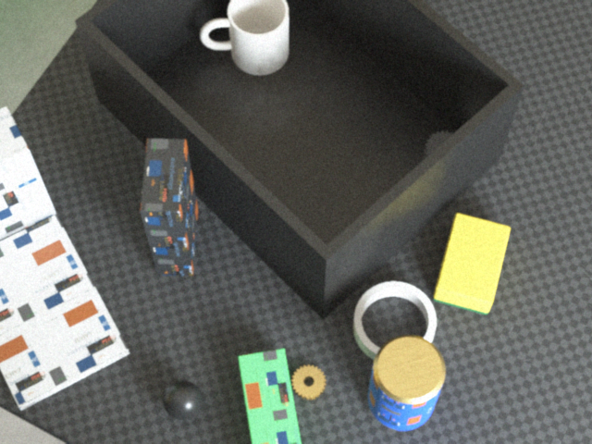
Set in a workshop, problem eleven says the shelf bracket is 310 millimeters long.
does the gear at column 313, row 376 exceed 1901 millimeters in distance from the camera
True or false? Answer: false
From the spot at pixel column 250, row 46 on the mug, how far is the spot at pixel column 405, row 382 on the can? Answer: about 468 millimeters
